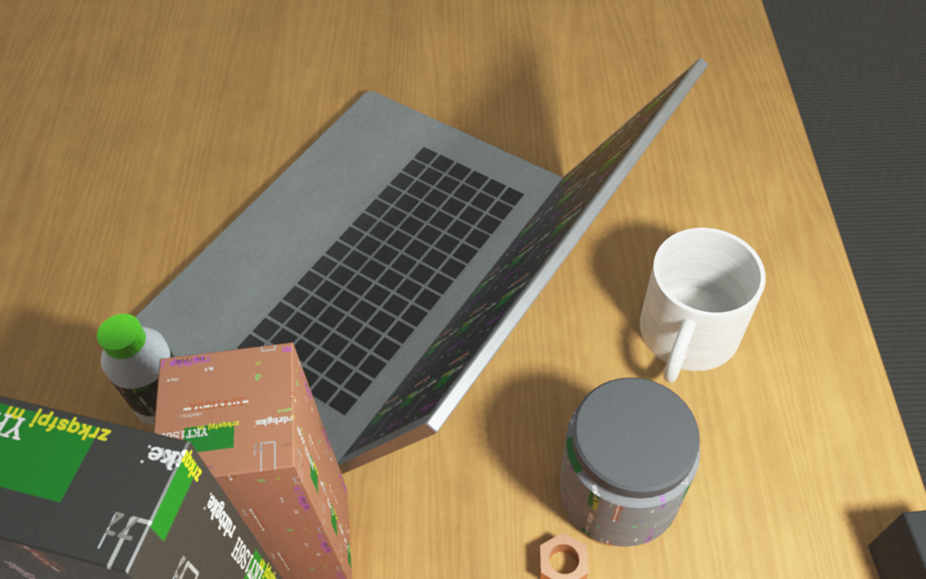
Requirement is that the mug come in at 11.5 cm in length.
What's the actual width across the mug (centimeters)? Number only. 7.7
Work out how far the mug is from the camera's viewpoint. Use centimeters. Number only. 73.1
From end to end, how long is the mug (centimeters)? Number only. 11.2
